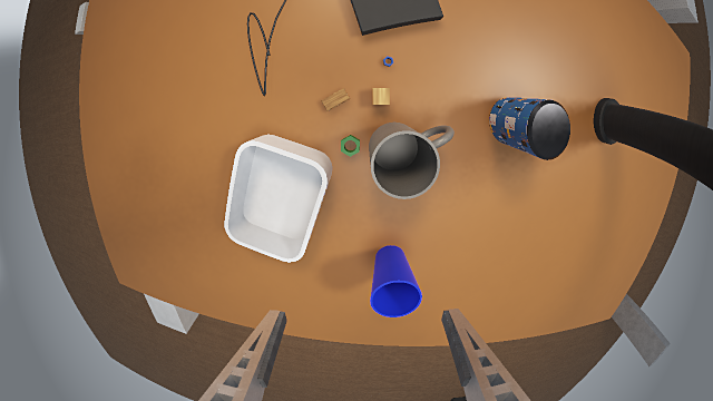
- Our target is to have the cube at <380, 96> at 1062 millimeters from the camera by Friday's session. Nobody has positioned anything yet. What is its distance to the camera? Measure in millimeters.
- The z-distance from the camera to the cube at <380, 96> is 317 millimeters.
